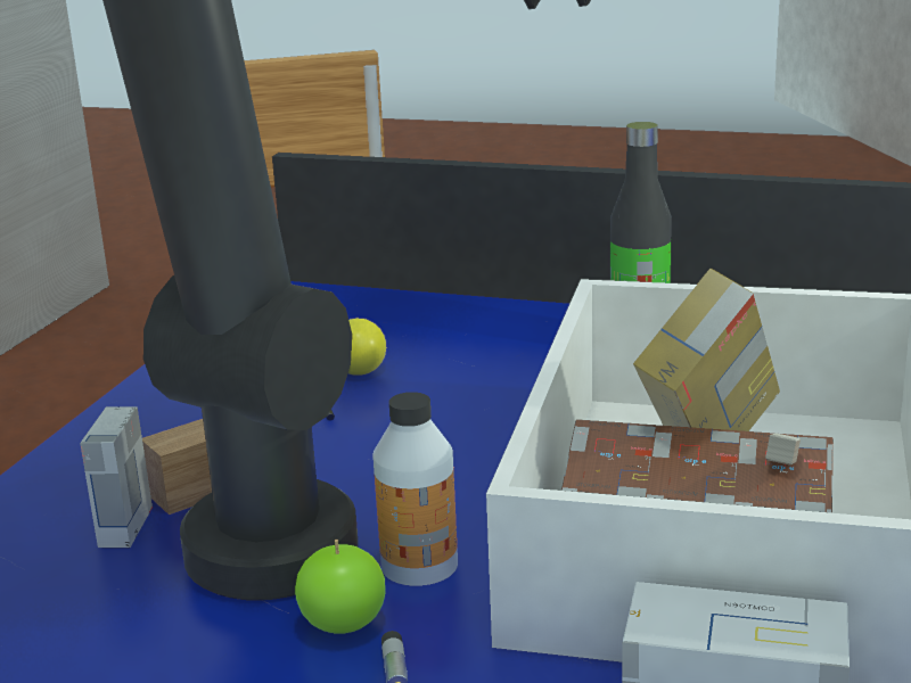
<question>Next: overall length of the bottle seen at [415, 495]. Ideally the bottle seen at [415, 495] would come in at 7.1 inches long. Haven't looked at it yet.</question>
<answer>5.7 inches</answer>
